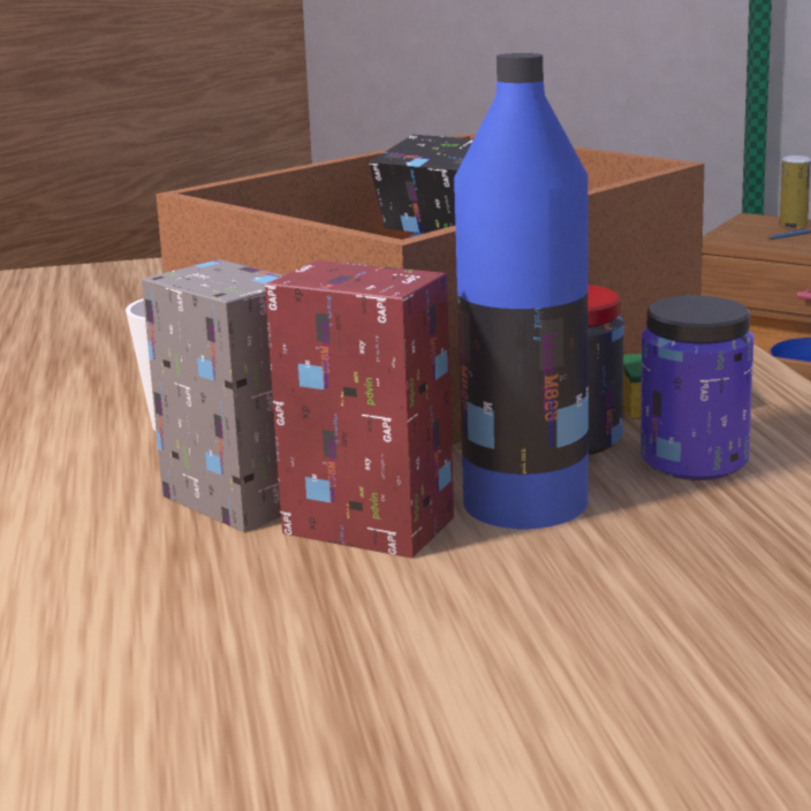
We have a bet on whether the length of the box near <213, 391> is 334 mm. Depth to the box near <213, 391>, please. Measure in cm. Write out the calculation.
Physical size: about 17.6 cm
Edges: (210, 516), (212, 261)
Apparent size = sqrt((212 - 210)^2 + (516 - 261)^2) = 255 px
Focal length: about 1310 px
Depth = focal length * physical size / apparent size = 1310 * 17.6 / 255 = 90.4 cm
